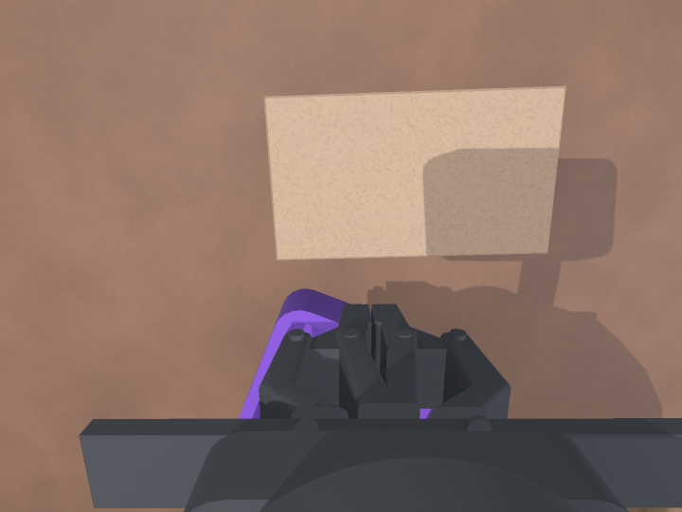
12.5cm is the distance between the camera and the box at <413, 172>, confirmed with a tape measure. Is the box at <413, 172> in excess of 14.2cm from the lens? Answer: No.
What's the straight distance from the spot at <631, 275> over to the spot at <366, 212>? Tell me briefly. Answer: Straight-line distance, the spot at <631, 275> to the spot at <366, 212>: 11cm.
